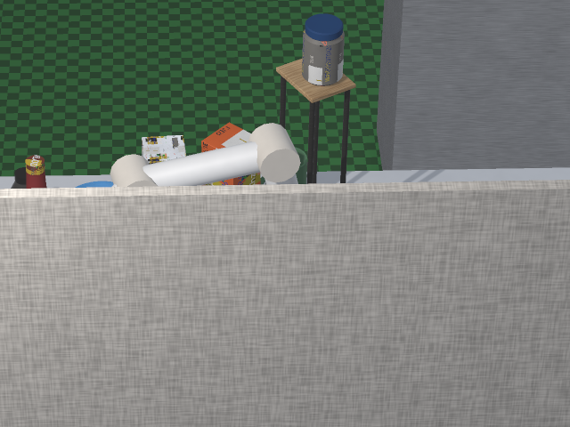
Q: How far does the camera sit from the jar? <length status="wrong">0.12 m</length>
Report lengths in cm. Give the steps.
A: Actual size ≈ 11.3 cm
Edge pixels: (321, 85), (324, 13)
Size in pixels = √((324 - 321)² + (85 - 13)²) = 72 px
Focal length ≈ 2210 px
Distance = focal length × actual size / size in pixels = 2210 × 11.3 / 72 = 346.8 cm
